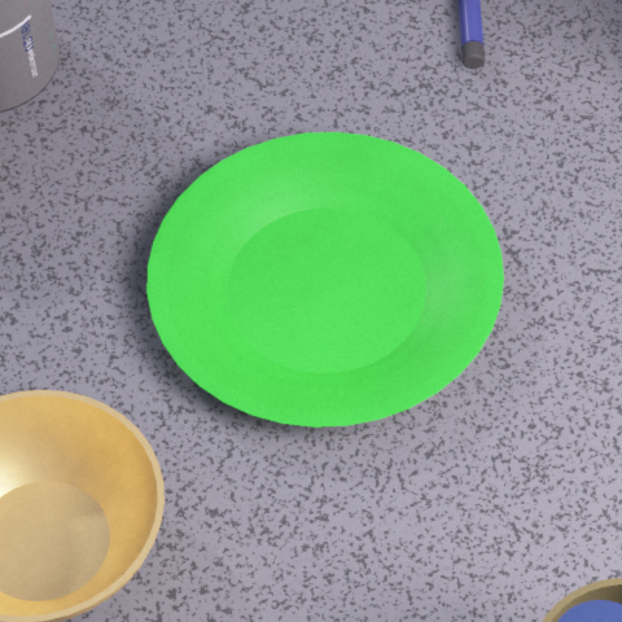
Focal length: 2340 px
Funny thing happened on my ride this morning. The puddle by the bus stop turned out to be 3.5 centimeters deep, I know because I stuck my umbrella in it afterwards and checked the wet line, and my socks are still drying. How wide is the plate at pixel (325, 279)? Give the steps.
Depth ≈ 110.8 cm
Opposite edges: (148, 279), (503, 279)
Apparent span = 503 − 148 = 355 px
Real span = depth × apparent span / focal length = 110.8 × 355 / 2340 = 16.8 cm
